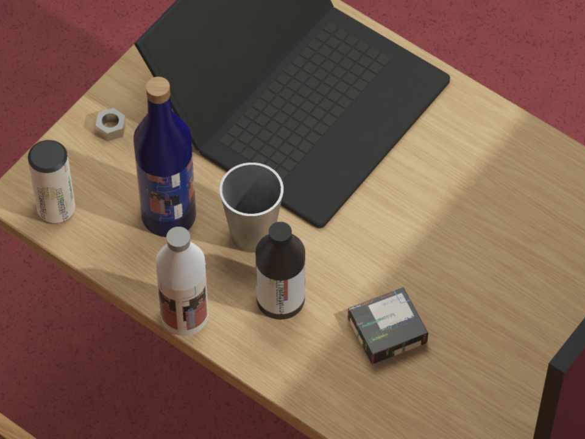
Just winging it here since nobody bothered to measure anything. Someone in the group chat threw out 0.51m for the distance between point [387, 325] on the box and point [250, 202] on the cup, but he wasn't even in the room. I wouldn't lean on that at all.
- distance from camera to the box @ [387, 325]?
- roughly 2.92m
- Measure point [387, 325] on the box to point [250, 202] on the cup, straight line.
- roughly 0.27m
